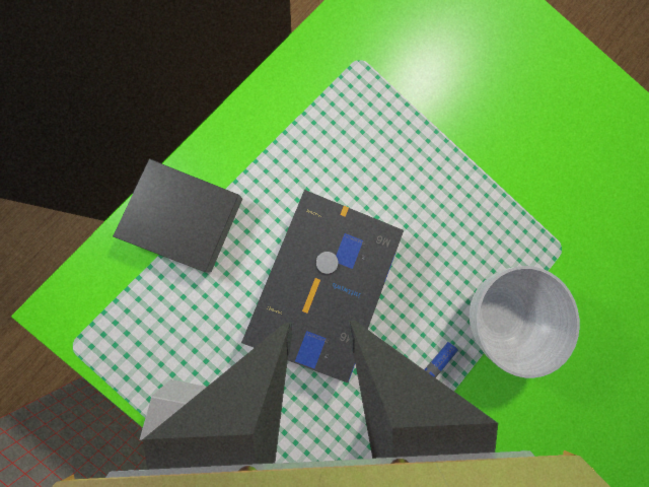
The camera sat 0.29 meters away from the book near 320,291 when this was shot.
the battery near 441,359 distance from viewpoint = 0.31 meters
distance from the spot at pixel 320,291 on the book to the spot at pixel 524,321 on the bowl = 0.25 meters
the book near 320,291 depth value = 0.29 meters
